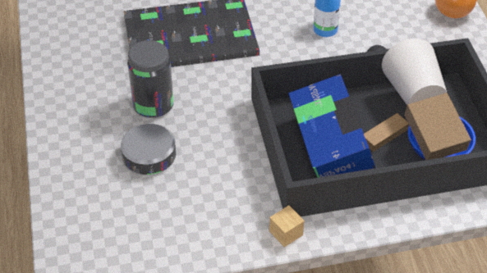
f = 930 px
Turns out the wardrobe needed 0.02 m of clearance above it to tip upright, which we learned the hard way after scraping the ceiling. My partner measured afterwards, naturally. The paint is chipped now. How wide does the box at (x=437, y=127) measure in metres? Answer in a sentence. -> For the box at (x=437, y=127), the width is 0.08 m.
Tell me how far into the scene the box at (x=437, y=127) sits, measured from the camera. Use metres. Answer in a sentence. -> The camera depth at the box at (x=437, y=127) is 1.45 m.
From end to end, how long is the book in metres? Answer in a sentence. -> The longest visible dimension of the book is 0.22 m.
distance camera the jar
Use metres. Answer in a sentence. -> The range from the camera to the jar is 1.48 m.
